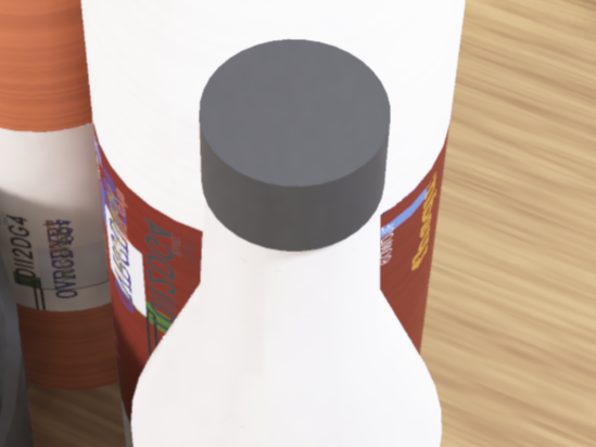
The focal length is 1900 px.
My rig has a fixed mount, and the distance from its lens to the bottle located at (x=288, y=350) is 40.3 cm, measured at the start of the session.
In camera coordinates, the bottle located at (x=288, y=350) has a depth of 40.3 cm.
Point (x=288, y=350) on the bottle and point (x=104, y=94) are 9.6 cm apart.
